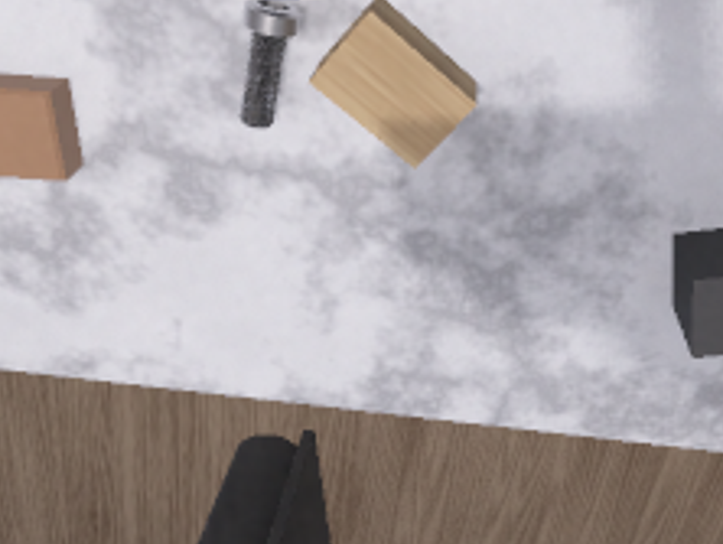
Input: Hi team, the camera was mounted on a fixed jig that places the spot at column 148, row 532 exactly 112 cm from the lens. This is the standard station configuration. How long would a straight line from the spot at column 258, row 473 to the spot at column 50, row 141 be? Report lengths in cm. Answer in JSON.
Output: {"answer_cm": 16.8}
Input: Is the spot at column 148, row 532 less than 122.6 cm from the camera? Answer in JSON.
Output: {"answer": true}
